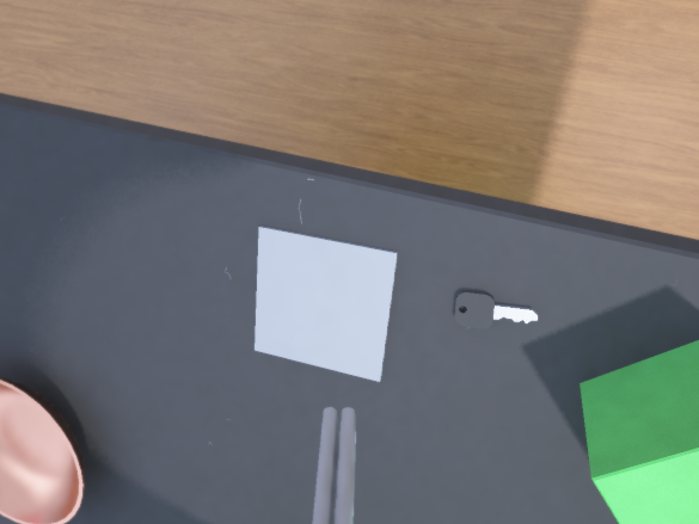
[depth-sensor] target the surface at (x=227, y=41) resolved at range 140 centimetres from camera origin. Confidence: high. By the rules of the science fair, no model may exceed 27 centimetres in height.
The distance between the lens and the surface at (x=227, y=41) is 140 centimetres.
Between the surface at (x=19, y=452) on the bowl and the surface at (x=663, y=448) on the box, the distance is 52 centimetres.
